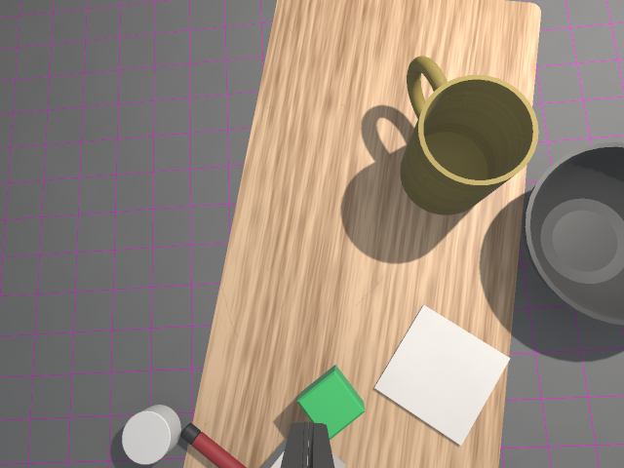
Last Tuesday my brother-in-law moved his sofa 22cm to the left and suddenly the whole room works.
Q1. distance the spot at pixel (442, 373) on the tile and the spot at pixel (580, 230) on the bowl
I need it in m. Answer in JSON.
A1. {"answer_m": 0.145}

